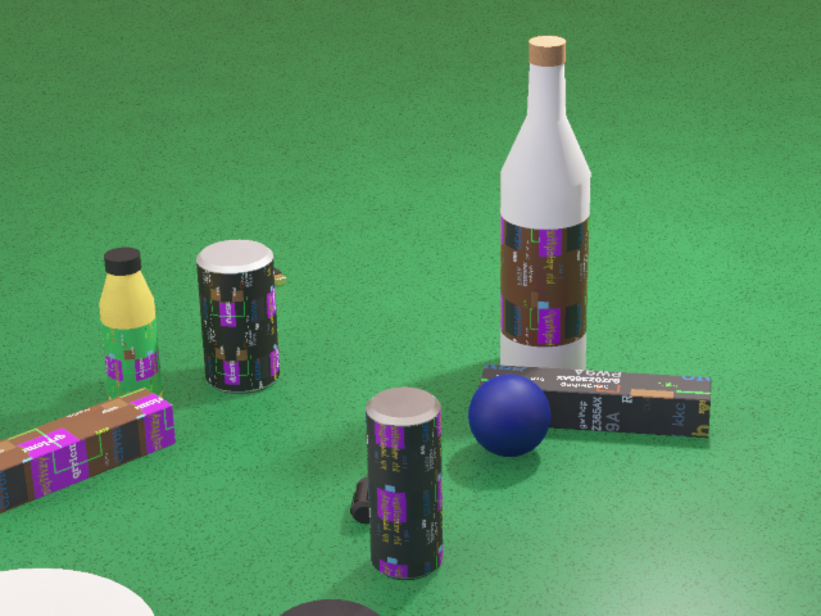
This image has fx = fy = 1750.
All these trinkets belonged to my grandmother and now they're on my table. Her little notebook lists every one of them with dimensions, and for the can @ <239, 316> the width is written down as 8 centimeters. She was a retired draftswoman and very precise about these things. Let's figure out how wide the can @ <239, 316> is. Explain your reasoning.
Real span ≈ 8.0 cm (as stated)
So the width is 8.0 cm.
